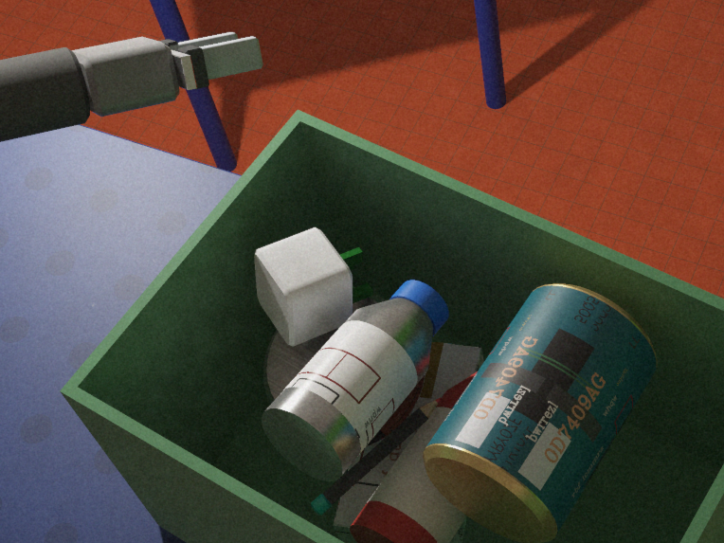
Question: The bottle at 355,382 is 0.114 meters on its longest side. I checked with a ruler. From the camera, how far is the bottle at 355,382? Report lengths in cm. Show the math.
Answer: Physical size = 11.4 cm (from the question)
Endpoints: (288, 461), (432, 288)
Size in the image = √((432 − 288)² + (461 − 288)²) = 225 px
Focal length ≈ 1330 px
Depth = focal length × physical size / size in the image = 1330 × 11.4 / 225 = 67.4 cm
